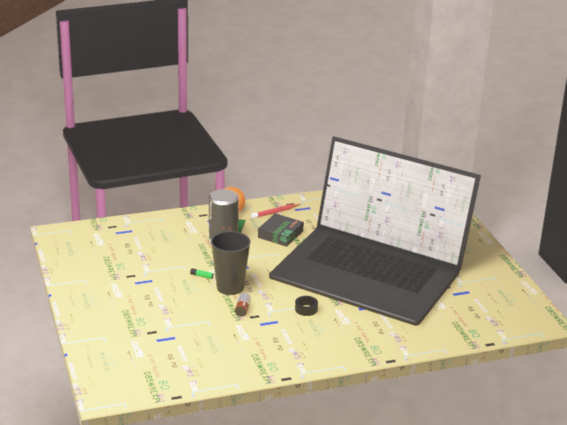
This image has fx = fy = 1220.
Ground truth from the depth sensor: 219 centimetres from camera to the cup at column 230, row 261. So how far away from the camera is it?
219 centimetres
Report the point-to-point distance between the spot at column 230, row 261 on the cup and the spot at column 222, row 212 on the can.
16 centimetres
